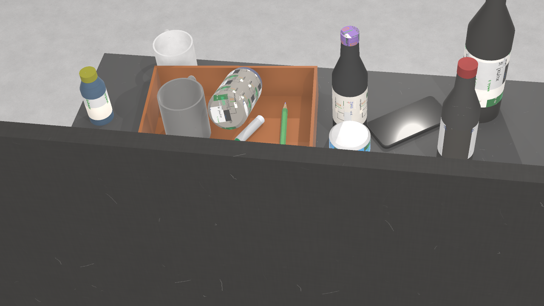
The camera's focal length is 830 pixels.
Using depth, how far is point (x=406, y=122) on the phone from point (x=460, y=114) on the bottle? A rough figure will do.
roughly 0.2 m
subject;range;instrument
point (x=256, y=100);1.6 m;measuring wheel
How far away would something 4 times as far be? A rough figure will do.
It works out to 6.4 m.
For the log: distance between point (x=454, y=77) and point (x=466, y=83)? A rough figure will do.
Straight line: 0.3 m.
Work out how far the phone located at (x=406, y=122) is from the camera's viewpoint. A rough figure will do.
The camera is 1.6 m from the phone located at (x=406, y=122).
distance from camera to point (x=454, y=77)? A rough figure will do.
1.7 m from the camera.
